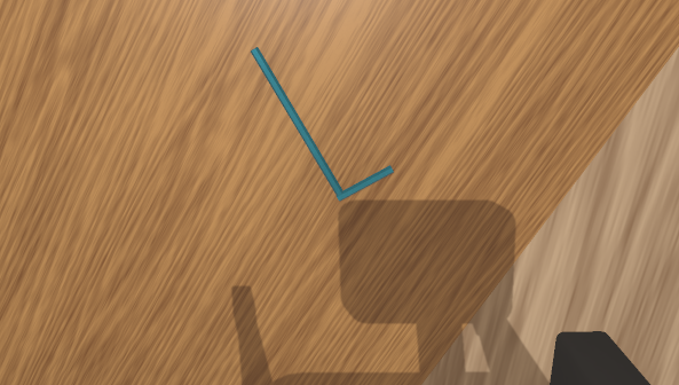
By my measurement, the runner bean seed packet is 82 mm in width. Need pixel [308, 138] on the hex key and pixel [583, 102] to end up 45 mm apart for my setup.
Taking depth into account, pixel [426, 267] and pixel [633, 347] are 104 mm apart.
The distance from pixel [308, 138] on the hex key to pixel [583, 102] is 110 mm.
